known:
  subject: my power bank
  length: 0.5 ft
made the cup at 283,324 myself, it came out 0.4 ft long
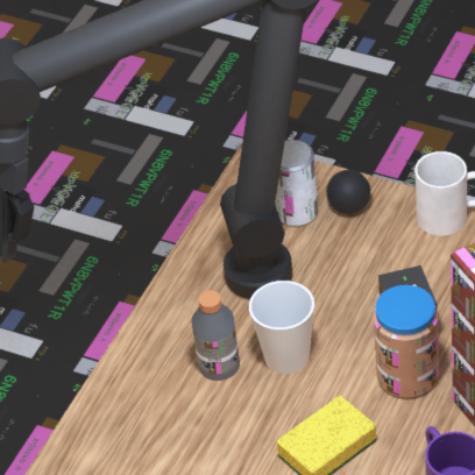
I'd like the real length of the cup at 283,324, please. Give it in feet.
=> It's 0.4 ft long.
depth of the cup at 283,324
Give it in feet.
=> The camera is 8.8 ft from the cup at 283,324.
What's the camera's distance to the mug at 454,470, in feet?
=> The depth is 8.3 ft.
